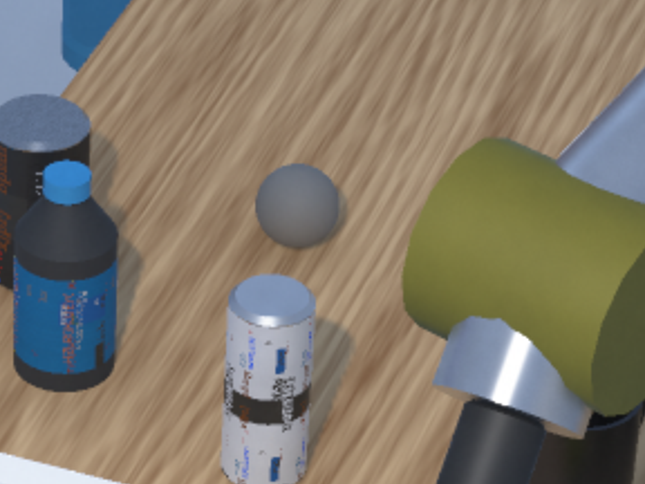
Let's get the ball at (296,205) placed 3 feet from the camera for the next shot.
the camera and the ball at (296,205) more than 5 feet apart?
Yes

